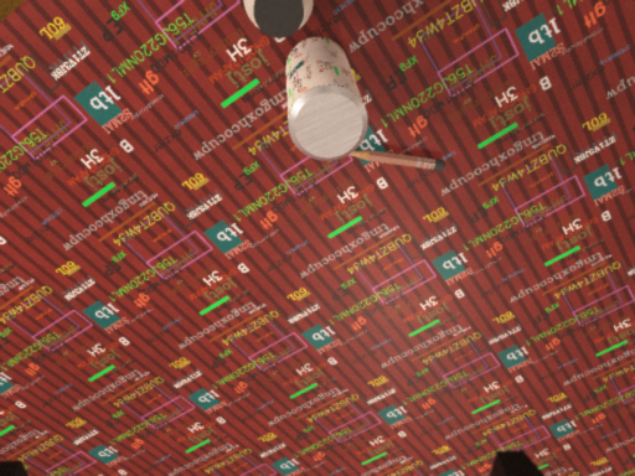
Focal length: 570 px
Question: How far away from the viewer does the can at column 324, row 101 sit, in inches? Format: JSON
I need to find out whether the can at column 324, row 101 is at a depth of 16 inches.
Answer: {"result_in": 14.3}

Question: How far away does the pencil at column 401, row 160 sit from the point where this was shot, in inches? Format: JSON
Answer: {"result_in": 20.8}

